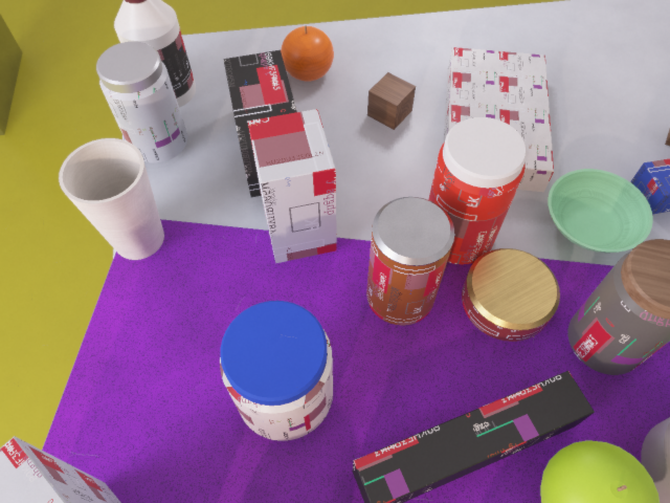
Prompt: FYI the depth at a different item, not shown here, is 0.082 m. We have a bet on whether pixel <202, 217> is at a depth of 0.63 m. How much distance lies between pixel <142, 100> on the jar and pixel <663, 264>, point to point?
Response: roughly 0.483 m

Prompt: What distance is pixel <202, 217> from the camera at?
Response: About 0.618 m from the camera.

